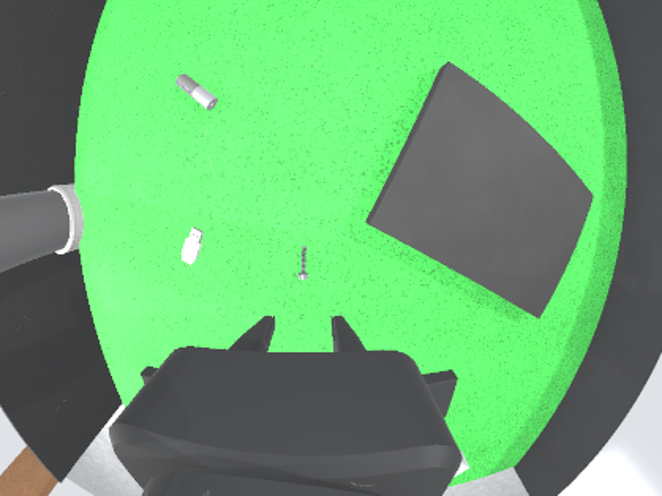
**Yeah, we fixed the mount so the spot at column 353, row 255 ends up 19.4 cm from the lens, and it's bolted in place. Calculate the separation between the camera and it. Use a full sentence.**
The range from the camera to the spot at column 353, row 255 is 19.4 cm.

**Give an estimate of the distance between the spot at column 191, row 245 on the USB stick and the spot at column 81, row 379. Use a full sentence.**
The Euclidean distance from the spot at column 191, row 245 on the USB stick to the spot at column 81, row 379 measures 41.1 cm.

